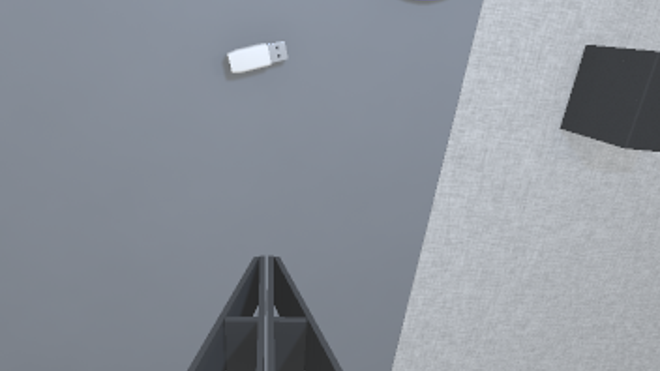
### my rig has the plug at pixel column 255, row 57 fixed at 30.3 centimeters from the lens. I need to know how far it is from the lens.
According to the information above, 30.3 centimeters.

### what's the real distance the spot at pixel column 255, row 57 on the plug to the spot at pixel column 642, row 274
It comes to 198.2 centimeters.

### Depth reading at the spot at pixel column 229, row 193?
Depth: 33.8 centimeters.

